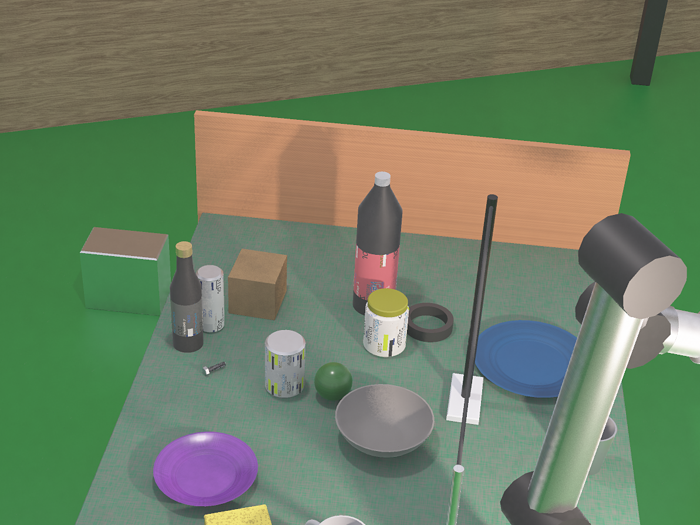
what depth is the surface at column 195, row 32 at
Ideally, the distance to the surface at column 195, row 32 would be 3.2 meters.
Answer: 4.25 meters
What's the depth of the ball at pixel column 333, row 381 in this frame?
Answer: 2.1 meters
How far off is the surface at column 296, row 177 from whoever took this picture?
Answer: 2.57 meters
